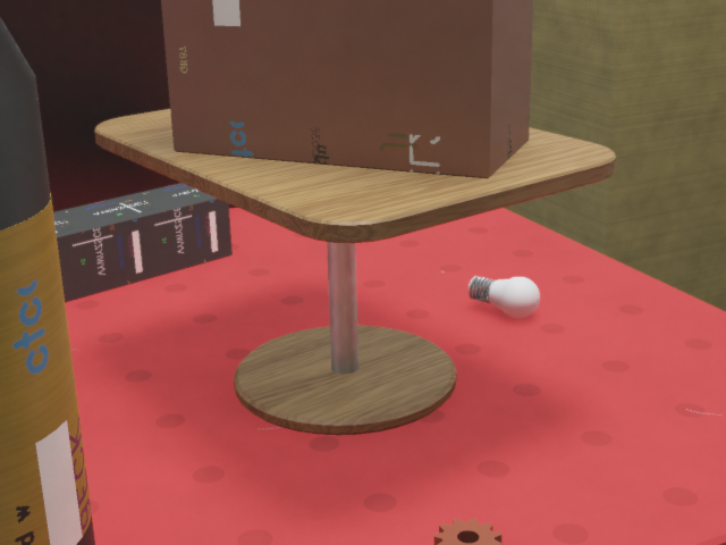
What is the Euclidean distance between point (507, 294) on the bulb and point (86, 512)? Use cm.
30.5 centimetres
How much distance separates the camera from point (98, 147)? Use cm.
76.3 centimetres
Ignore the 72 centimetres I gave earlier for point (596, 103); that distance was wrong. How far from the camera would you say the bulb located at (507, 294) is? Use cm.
60.6 centimetres
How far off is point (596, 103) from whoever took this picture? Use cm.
222 centimetres
